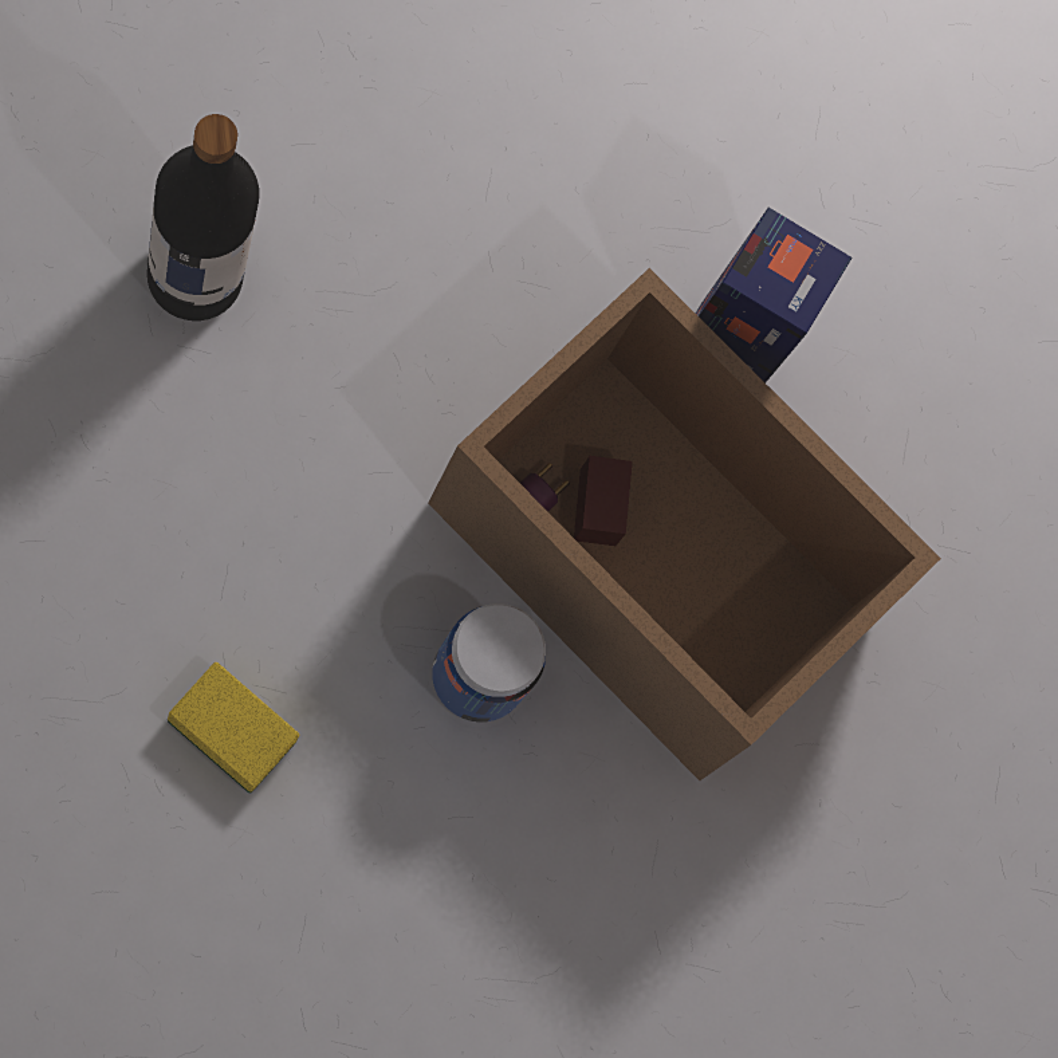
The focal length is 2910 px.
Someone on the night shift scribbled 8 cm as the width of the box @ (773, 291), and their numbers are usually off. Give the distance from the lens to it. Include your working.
Real span: about 7.3 cm
Edges: (728, 264), (811, 322)
Span in pixels = sqrt((811 - 728)^2 + (322 - 264)^2) = 101 px
Distance from the camera = focal length * real span / span in pixels = 2910 * 7.3 / 101 = 210.3 cm
